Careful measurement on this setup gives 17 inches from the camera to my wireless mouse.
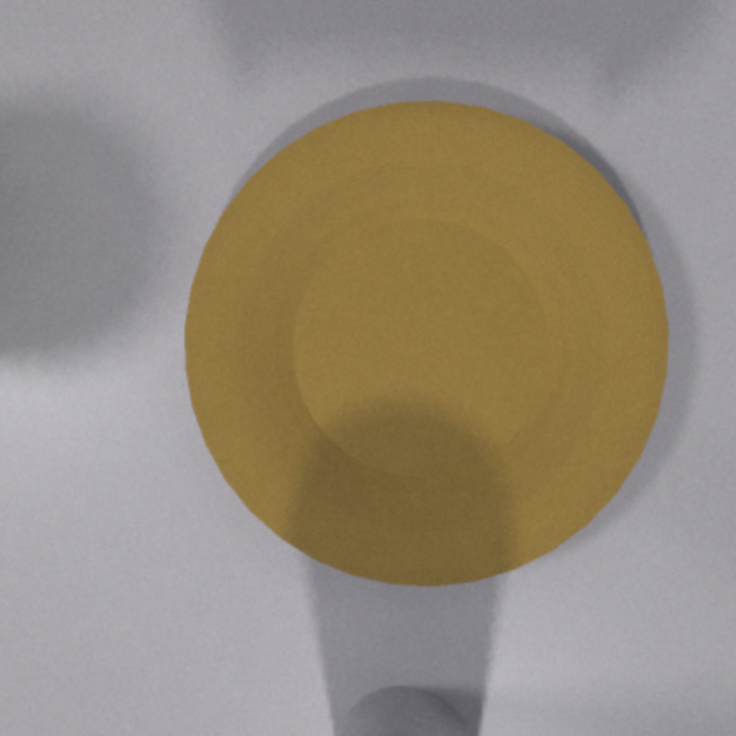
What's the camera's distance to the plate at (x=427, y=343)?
Approximately 8.4 inches.
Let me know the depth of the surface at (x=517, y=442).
Approximately 8.2 inches.
